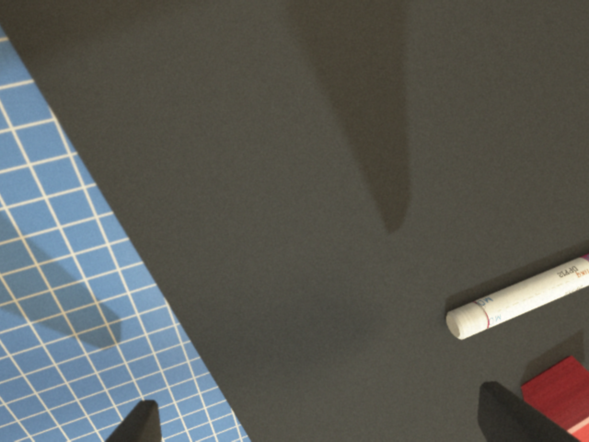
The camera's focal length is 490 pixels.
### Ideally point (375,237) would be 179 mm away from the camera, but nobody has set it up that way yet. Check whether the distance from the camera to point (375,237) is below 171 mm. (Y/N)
Y

